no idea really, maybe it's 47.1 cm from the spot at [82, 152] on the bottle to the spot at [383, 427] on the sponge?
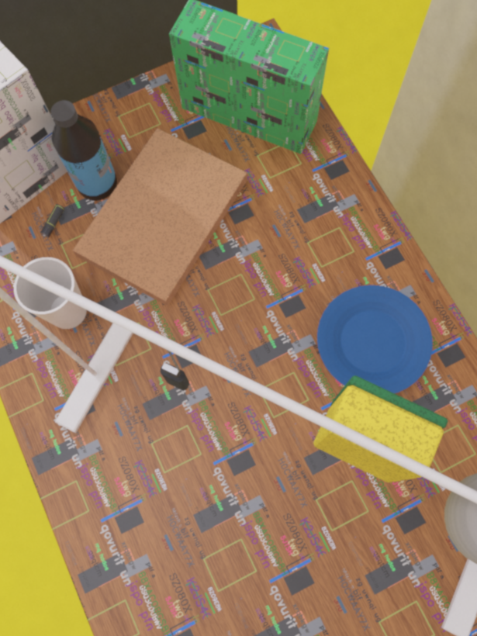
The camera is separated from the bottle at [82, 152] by 80.8 cm.
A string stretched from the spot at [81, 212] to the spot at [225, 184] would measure 21.9 cm.
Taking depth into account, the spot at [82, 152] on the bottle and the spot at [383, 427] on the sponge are 60.5 cm apart.
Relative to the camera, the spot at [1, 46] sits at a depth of 75.1 cm.
